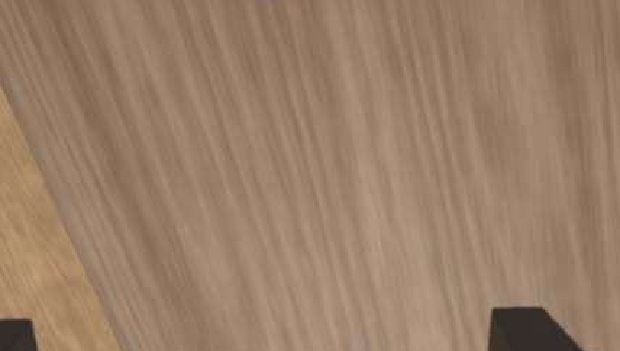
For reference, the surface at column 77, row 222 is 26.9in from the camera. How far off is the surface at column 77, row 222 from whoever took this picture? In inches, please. 26.9in
